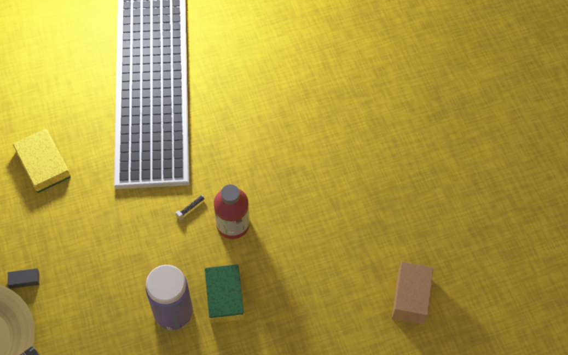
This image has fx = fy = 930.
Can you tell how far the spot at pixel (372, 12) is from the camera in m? 1.83
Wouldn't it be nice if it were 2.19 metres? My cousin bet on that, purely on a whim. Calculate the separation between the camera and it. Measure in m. 1.83
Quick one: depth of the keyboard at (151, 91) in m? 1.72
